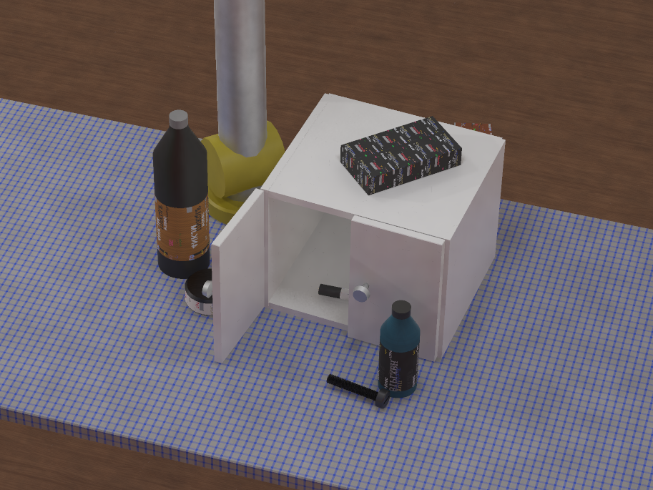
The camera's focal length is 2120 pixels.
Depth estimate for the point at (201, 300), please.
Depth: 3.45m.
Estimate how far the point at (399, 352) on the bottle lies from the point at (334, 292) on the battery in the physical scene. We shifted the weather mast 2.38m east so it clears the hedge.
The distance is about 0.25m.
